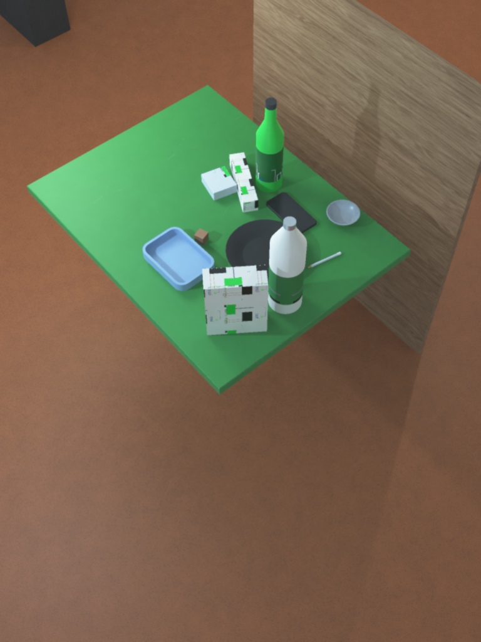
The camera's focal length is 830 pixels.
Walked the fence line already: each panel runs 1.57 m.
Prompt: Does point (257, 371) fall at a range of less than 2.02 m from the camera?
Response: Nope

